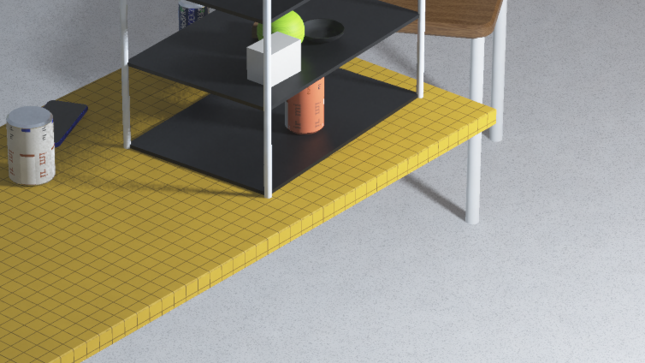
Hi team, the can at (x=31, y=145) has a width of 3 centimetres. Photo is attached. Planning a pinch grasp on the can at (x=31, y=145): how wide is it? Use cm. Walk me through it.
True size = 3.0 cm (given)
There's nothing to calculate: the width is 3.0 cm.
